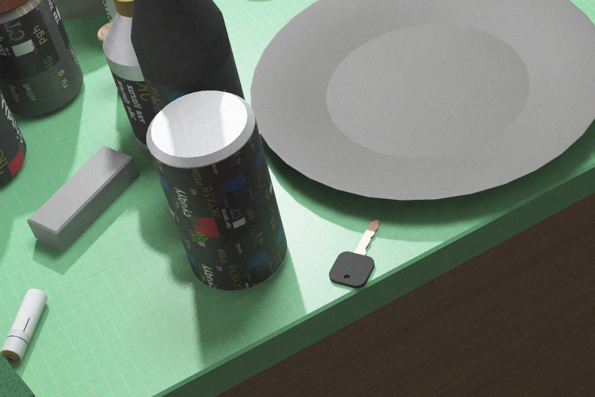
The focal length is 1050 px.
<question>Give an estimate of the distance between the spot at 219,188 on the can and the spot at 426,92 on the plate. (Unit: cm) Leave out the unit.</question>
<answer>23.3</answer>
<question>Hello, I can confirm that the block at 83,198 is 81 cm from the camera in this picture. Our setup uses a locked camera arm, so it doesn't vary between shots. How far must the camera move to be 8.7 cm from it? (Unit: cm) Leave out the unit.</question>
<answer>72.3</answer>
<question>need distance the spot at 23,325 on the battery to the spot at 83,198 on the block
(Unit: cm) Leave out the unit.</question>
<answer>11.6</answer>
